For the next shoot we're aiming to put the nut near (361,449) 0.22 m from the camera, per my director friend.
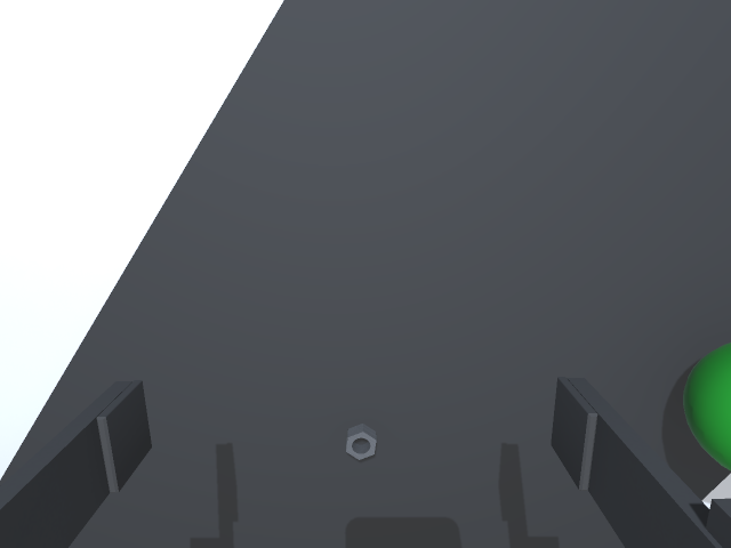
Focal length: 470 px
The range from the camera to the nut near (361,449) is 0.213 m.
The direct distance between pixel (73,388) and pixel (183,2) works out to 0.166 m.
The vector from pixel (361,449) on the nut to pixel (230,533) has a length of 0.081 m.
